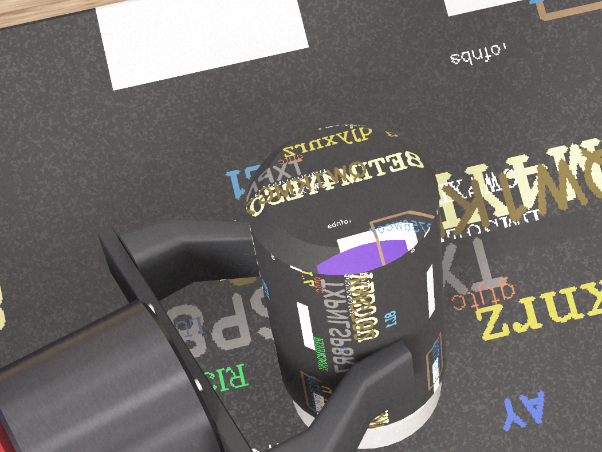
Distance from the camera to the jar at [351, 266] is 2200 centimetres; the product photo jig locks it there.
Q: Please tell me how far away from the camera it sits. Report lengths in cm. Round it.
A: About 45 centimetres, going by the photo. Is 2200 centimetres a typo?
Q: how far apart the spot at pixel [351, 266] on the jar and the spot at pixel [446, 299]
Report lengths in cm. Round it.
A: 18 centimetres.
